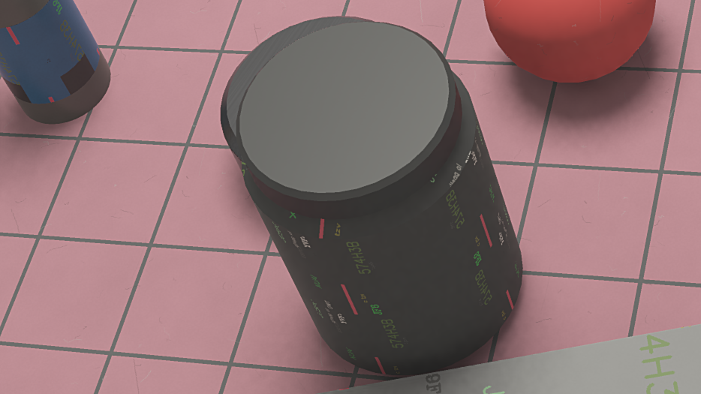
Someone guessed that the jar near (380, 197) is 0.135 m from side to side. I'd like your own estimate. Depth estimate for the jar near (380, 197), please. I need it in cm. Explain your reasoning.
True size ≈ 8.3 cm
Edges: (270, 235), (490, 162)
Size in the image = √((490 - 270)² + (235 - 162)²) = 232 px
Focal length ≈ 1920 px
Distance from the camera = focal length · true size / size in the image = 1920 · 8.3 / 232 = 68.7 cm
